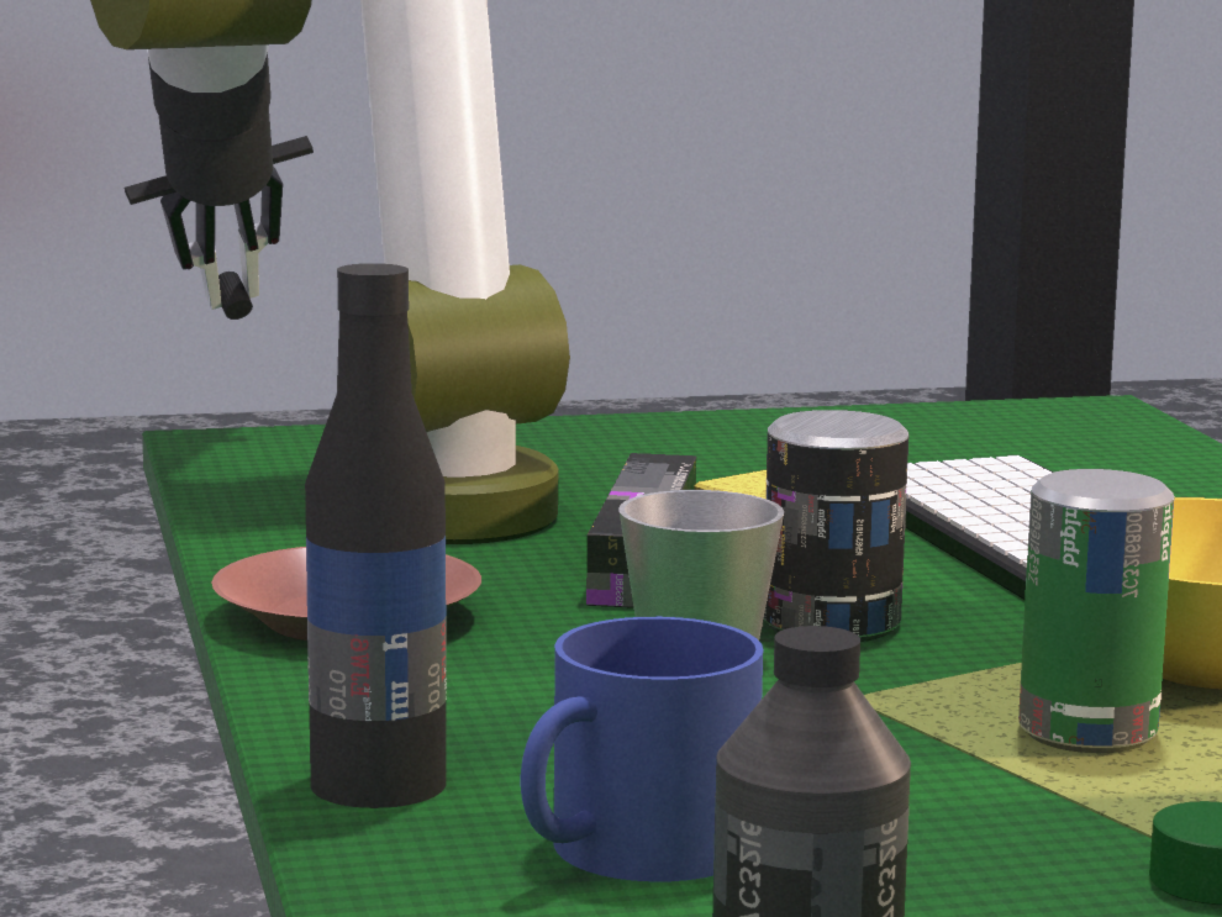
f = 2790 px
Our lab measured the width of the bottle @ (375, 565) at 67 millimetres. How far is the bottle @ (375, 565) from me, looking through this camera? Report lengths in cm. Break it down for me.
Actual size ≈ 6.7 cm (given)
Edge pixels: (306, 536), (445, 535)
Size in the image = √((445 - 306)² + (536 - 535)²) = 139 px
Depth = focal length × actual size / size in the image = 2790 × 6.7 / 139 = 134.5 cm
